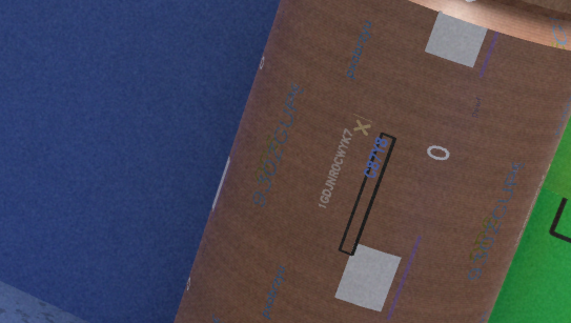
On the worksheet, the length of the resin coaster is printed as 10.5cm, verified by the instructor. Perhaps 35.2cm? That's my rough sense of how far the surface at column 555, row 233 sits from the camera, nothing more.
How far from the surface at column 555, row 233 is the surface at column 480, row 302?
10.6cm.
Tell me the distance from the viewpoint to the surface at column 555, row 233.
40cm.
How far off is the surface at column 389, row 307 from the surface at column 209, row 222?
5.1cm.
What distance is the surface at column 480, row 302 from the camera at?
30.1cm.
